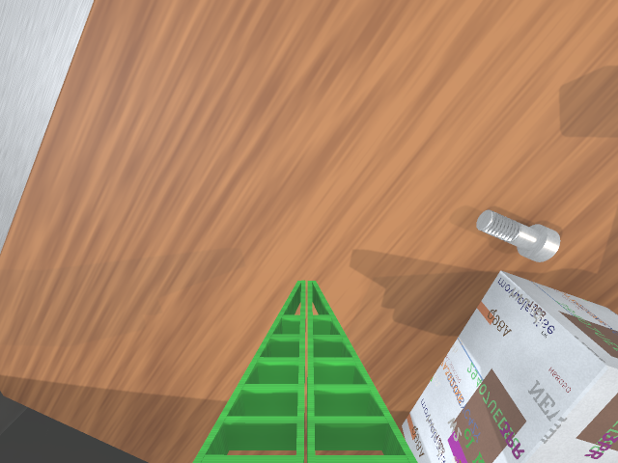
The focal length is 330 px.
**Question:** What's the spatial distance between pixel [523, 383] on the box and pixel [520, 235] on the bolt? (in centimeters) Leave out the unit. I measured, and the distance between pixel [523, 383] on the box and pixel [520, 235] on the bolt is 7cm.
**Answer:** 7

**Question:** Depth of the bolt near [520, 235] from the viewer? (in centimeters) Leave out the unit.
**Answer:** 16.6

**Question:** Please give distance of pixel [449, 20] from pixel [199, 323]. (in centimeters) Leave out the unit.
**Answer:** 21.4

